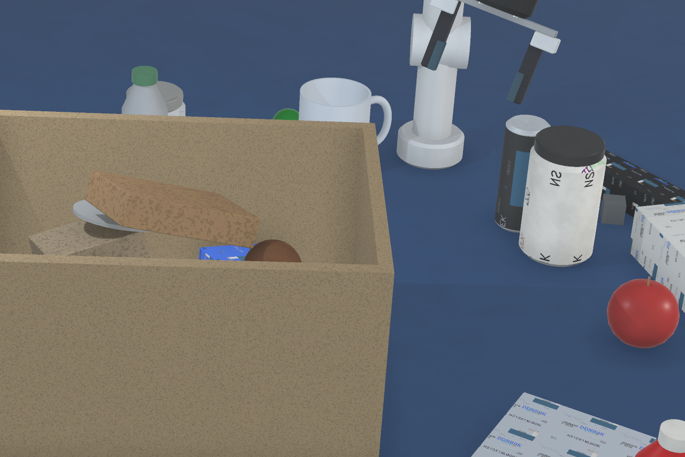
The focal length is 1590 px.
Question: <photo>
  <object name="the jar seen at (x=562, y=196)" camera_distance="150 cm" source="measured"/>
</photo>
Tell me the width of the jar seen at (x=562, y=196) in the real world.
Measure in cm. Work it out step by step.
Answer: Distance ≈ 150.0 cm (your figure)
Opposite edges: (525, 191), (600, 200)
Size in pixels = sqrt((600 - 525)^2 + (200 - 191)^2) = 76 px
Physical size = distance * size in pixels / focal length = 150.0 * 76 / 1590 = 7.2 cm
